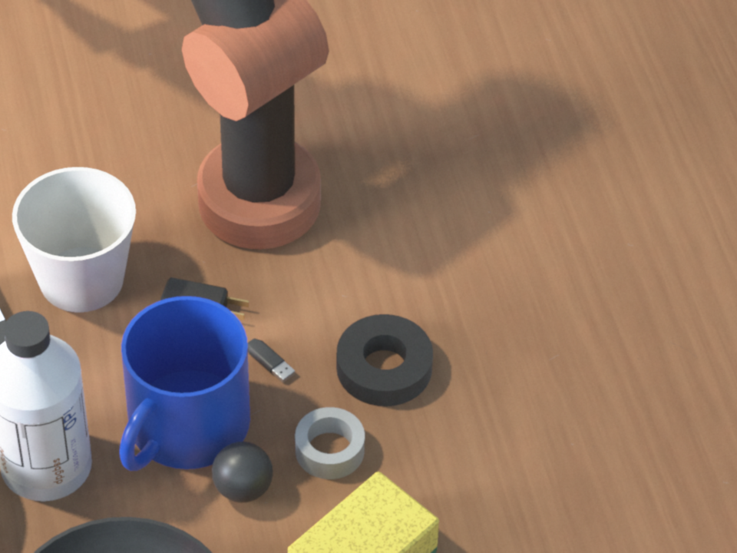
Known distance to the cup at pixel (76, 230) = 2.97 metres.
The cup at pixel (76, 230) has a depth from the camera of 2.97 metres.
